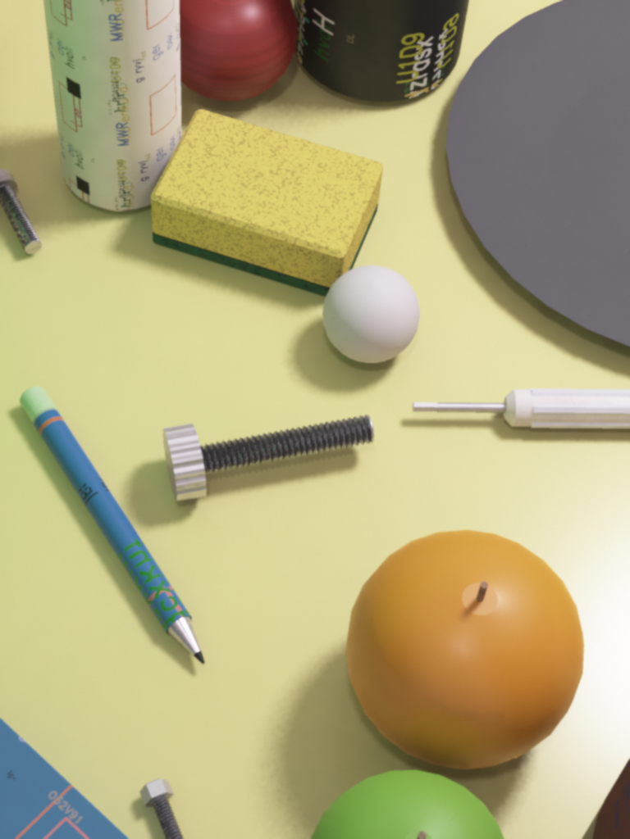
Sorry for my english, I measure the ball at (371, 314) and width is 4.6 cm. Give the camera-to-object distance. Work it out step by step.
True size = 4.6 cm, as given
Opposite edges: (322, 314), (419, 314)
Size in the image = 419 - 322 = 97 px
Focal length ≈ 1630 px
Distance from the camera = focal length × true size / size in the image = 1630 × 4.6 / 97 = 77.3 cm
